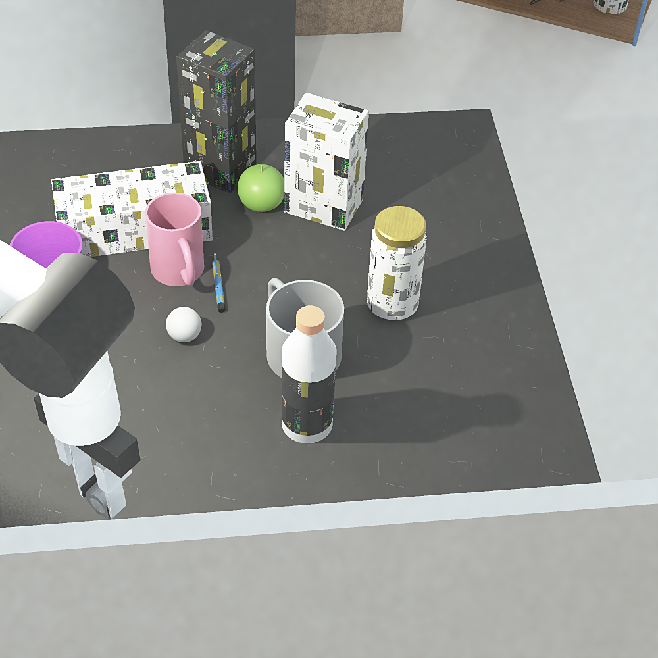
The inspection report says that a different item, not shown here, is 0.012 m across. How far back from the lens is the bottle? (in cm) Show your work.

Physical span ~ 5.8 cm
Edge pixels: (281, 374), (335, 374)
Apparent span = 335 - 281 = 54 px
Focal length ~ 1320 px
Depth = focal length * physical span / apparent span = 1320 * 5.8 / 54 = 141.8 cm
